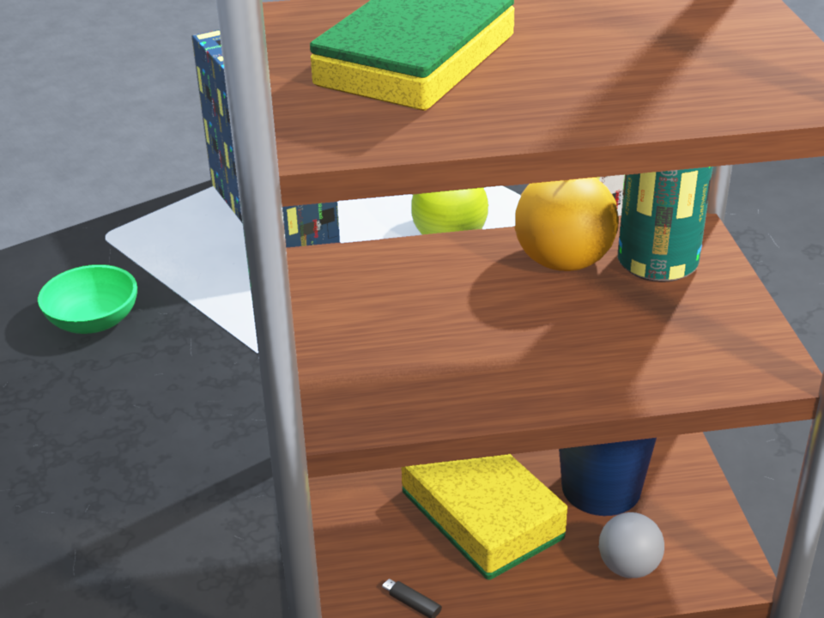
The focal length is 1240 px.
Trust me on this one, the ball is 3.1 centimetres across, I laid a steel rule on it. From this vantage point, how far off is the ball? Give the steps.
Physical span = 3.1 cm (your figure)
Opposite edges: (599, 545), (663, 545)
Apparent span = 663 − 599 = 64 px
Depth = focal length × physical span ÷ apparent span = 1240 × 3.1 ÷ 64 = 60.1 cm
